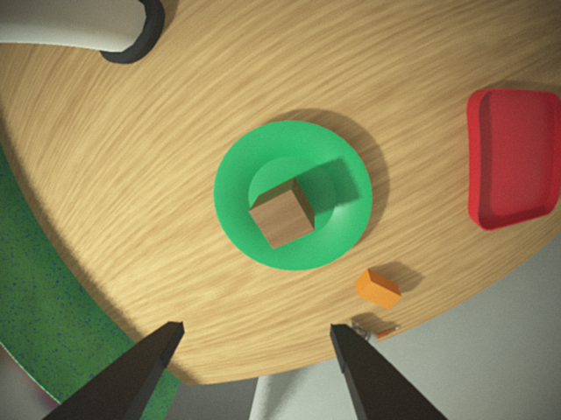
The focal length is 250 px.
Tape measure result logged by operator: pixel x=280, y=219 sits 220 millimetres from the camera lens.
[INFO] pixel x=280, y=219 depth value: 220 millimetres
